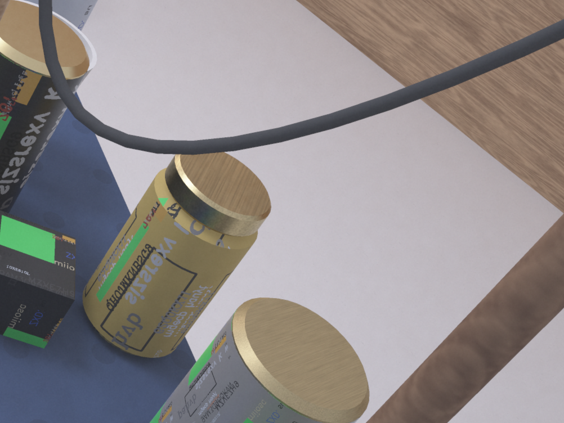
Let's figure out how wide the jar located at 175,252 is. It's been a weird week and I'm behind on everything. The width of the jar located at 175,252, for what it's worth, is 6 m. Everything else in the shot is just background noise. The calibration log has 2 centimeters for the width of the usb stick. About 6 centimeters, going by the photo. Is 6 m a typo?
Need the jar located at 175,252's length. close to 12 centimeters
